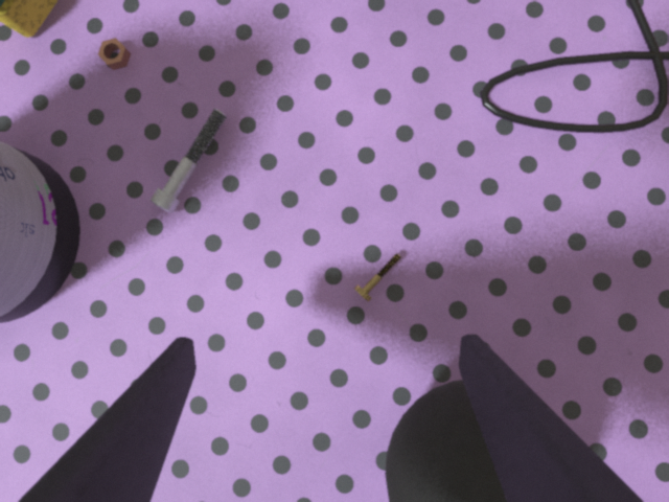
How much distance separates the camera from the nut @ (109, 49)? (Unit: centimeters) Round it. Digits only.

19

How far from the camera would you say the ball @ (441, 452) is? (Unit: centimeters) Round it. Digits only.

13

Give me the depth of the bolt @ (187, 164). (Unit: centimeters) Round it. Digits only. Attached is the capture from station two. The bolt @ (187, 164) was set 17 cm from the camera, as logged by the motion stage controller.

17

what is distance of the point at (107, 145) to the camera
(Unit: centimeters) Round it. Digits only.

18

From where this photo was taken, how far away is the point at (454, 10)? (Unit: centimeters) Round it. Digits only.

18

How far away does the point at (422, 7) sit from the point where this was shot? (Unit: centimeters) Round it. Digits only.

18

